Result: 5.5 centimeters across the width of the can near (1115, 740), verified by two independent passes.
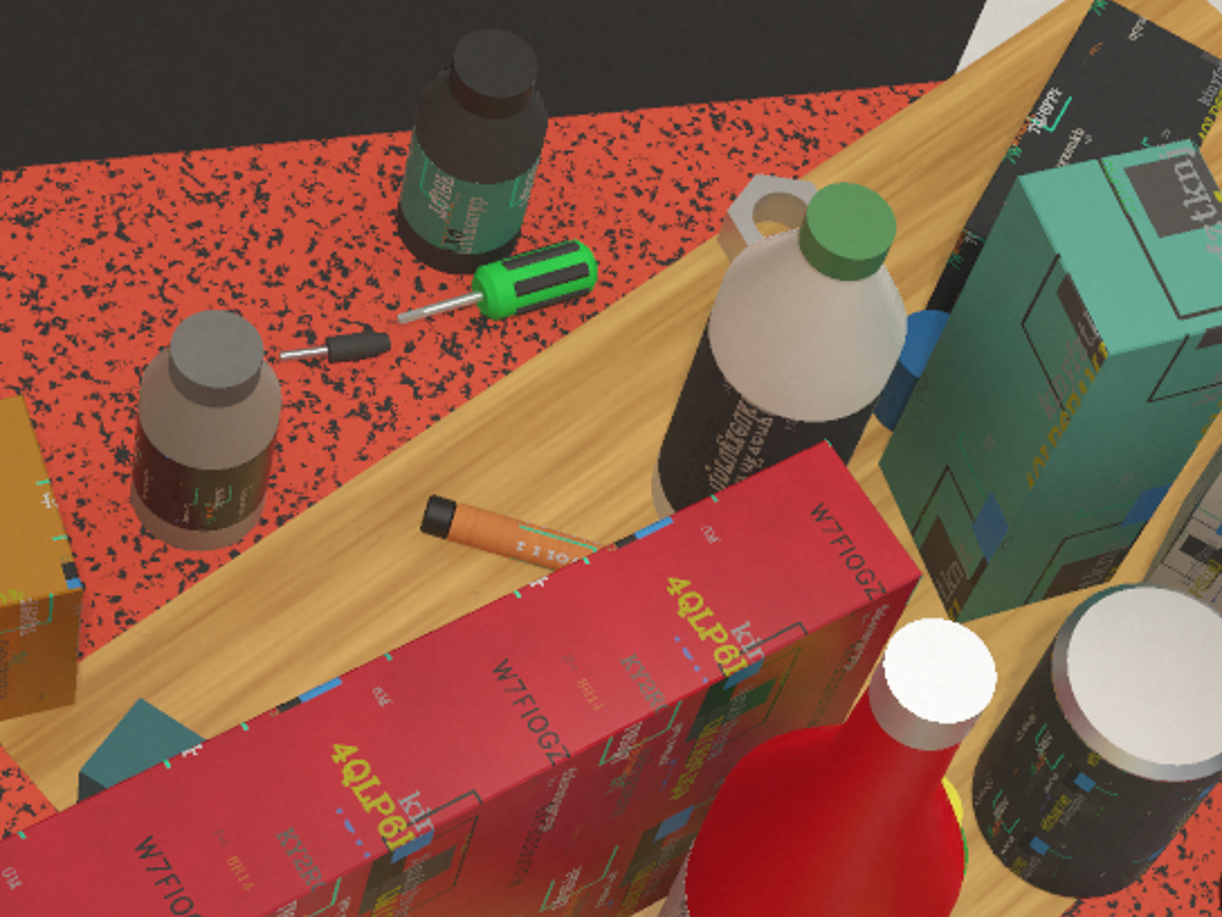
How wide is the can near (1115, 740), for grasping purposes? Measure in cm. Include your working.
Real size ~ 5.5 cm (given)
Answer: 5.5 cm
